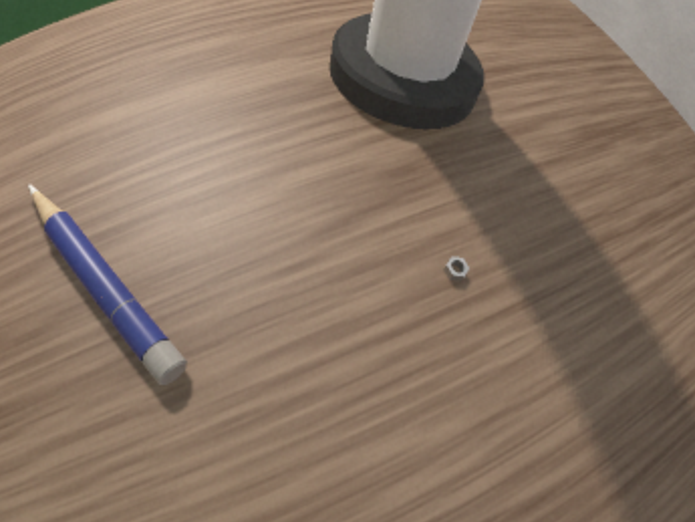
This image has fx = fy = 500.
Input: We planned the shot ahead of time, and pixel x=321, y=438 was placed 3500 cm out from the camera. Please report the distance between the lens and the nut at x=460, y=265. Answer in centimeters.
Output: 22.9 cm
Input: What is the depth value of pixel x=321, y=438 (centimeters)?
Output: About 18.4 cm, going by the photo. Is 3500 cm a typo?
